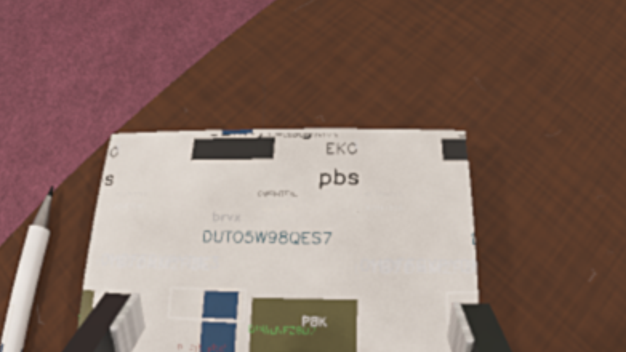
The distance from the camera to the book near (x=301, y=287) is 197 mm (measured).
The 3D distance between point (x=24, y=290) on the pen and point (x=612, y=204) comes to 280 mm.
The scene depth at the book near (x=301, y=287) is 197 mm.
